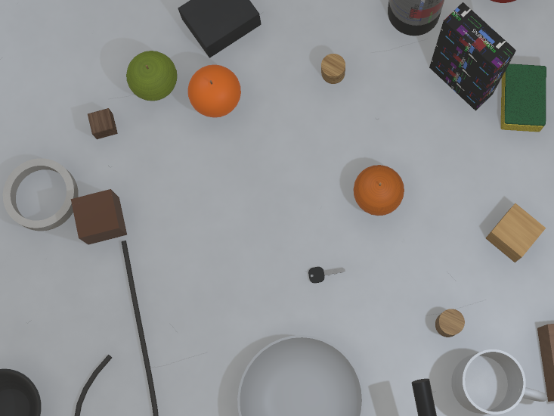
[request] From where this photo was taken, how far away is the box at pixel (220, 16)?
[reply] Approximately 1.37m
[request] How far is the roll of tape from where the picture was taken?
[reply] Approximately 1.34m
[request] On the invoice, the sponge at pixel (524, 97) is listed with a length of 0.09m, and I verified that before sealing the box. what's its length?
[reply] 0.09m
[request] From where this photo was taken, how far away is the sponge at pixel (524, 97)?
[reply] Approximately 1.32m
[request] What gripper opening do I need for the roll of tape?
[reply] Approximately 0.1m
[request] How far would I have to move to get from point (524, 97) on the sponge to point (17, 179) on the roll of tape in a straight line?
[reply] Approximately 0.69m
